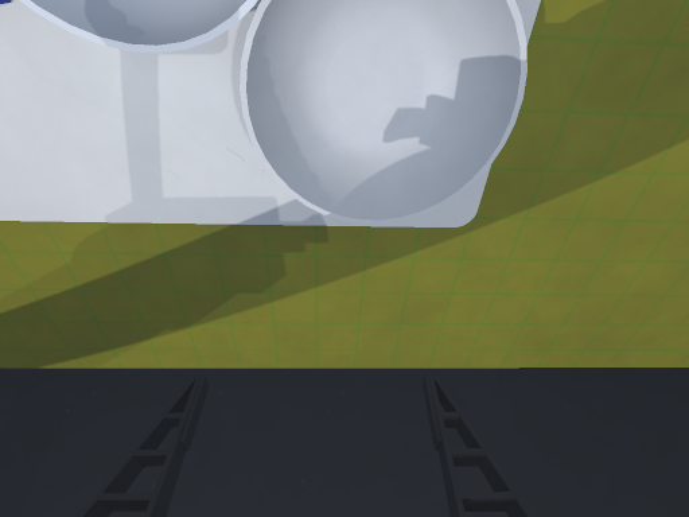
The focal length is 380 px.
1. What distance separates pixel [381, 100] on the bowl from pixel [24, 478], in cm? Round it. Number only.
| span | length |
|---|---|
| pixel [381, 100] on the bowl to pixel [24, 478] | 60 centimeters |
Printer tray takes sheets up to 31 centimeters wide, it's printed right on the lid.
60
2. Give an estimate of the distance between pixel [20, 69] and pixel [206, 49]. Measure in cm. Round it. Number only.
11
